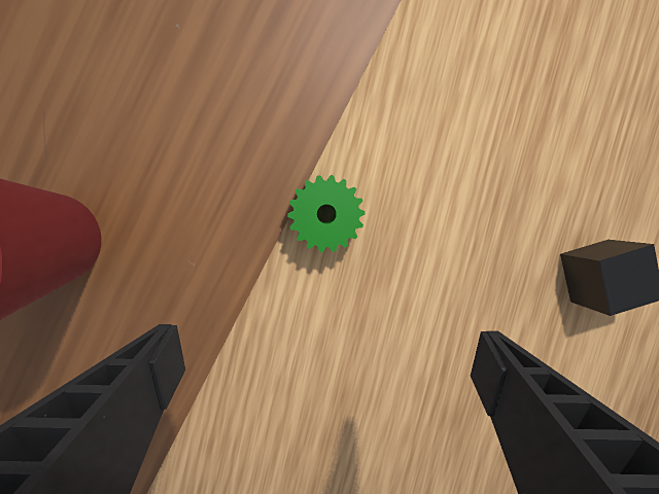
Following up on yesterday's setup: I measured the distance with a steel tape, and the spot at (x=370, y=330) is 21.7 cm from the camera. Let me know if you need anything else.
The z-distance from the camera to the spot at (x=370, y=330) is 21.7 cm.
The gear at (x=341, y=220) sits 18.7 cm from the camera.
